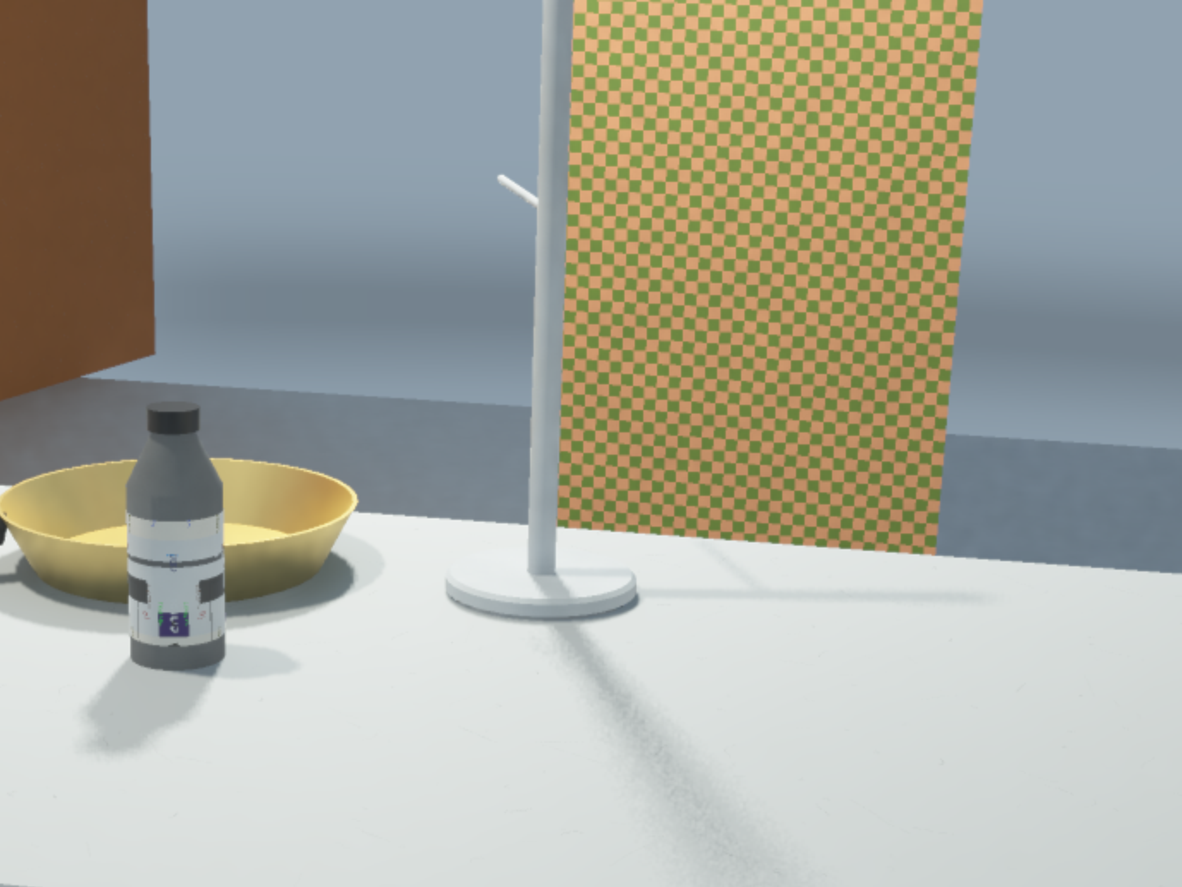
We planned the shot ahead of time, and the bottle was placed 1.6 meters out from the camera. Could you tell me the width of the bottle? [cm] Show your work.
Depth = 160.0 cm, as given
Edge pixels: (127, 537), (223, 534)
Span in pixels = √((223 - 127)² + (537 - 534)²) = 96 px
Focal length ≈ 2010 px
Actual span = depth · span in pixels / focal length = 160.0 · 96 / 2010 = 7.6 cm
